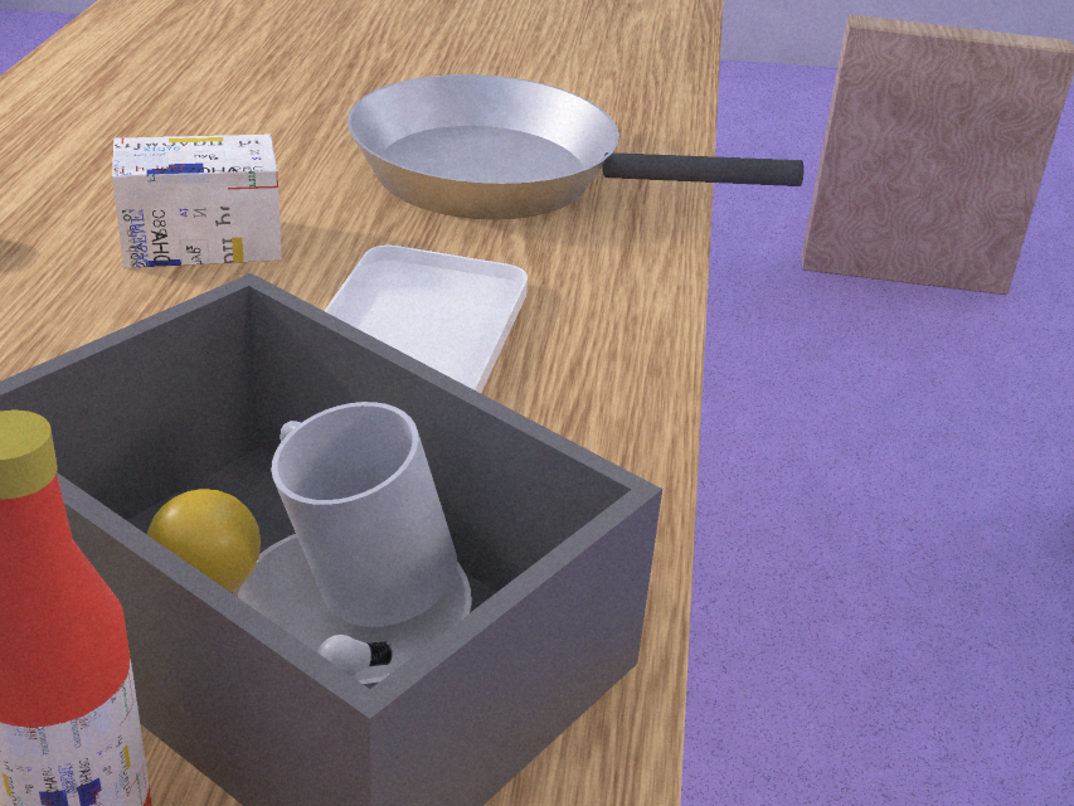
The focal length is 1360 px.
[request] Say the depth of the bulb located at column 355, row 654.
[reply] around 0.657 m
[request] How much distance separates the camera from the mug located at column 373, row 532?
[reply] around 0.659 m
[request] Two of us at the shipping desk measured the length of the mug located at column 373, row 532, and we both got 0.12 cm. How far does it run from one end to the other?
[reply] 0.12 cm can't be right. It looks like about 0.115 m.
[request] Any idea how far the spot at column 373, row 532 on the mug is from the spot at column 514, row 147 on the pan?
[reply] around 0.68 m
